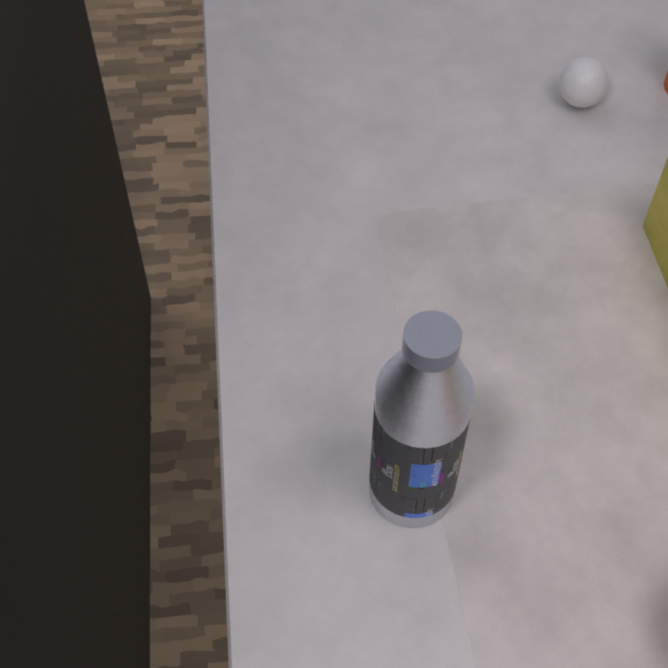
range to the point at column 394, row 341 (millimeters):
749
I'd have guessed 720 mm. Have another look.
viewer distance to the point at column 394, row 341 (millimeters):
749
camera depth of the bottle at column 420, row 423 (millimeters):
566
